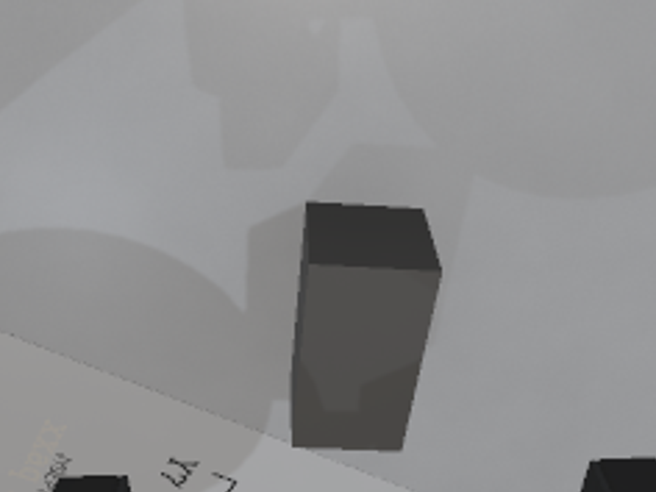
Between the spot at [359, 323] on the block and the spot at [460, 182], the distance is 3.8 centimeters.
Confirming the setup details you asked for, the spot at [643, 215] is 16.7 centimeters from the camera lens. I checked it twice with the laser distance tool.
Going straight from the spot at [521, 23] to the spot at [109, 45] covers 7.6 centimeters.
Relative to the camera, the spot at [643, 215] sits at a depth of 16.7 centimeters.
